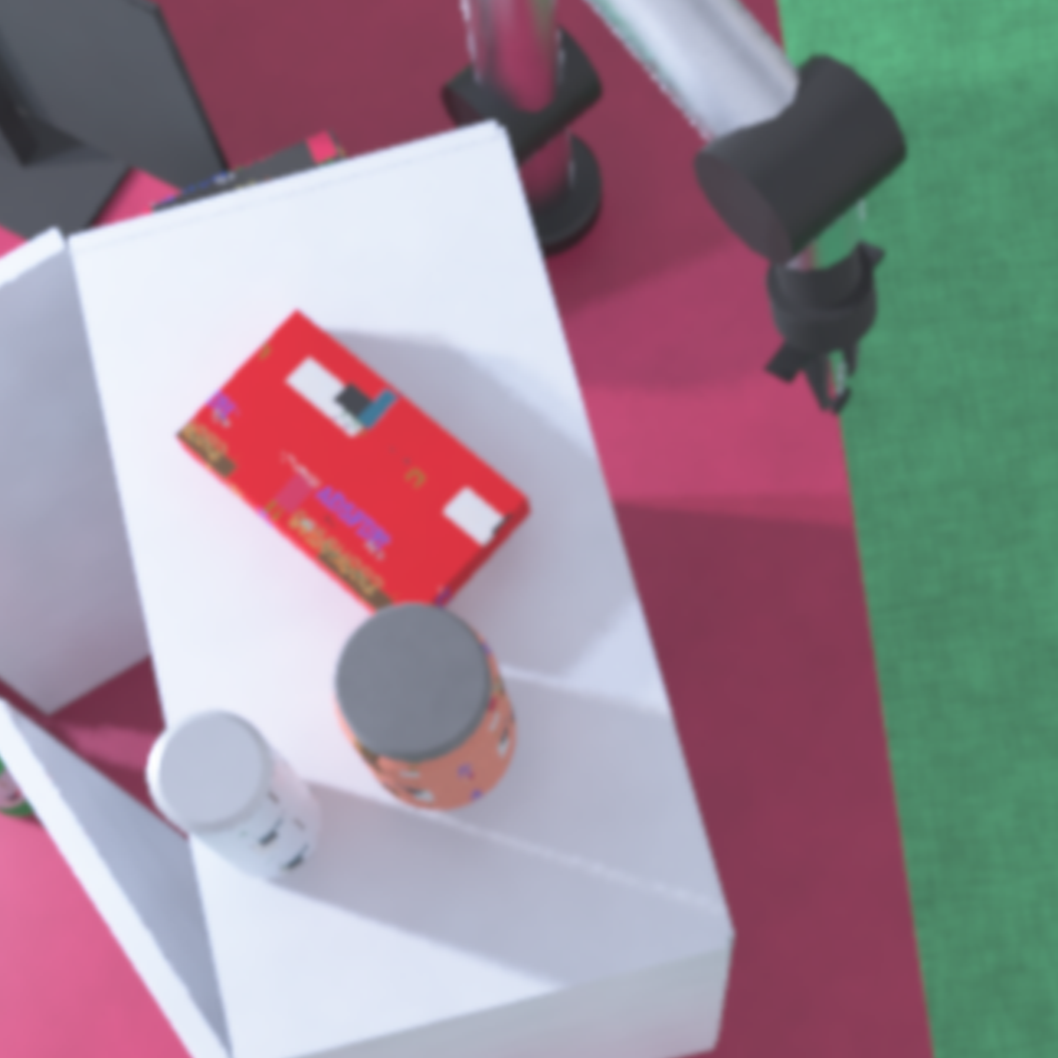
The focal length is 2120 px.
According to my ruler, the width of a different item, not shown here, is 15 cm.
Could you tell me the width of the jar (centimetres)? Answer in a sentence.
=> Edge to edge, the jar spans 7 cm.
